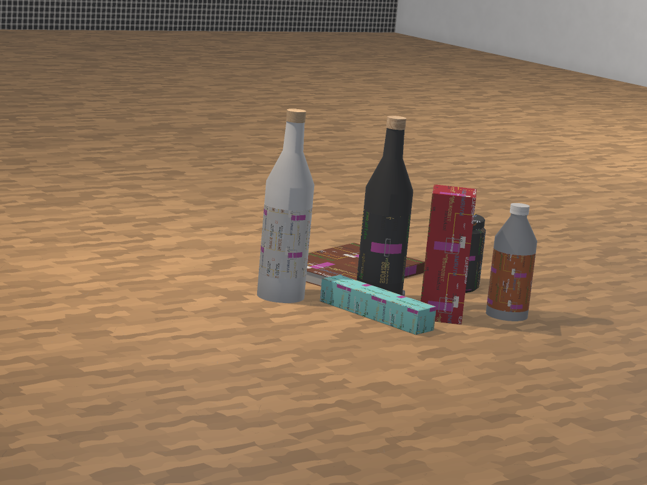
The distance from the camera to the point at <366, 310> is 2.39 m.
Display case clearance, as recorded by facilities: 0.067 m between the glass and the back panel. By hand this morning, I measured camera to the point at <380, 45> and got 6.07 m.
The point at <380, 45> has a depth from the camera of 6.07 m.
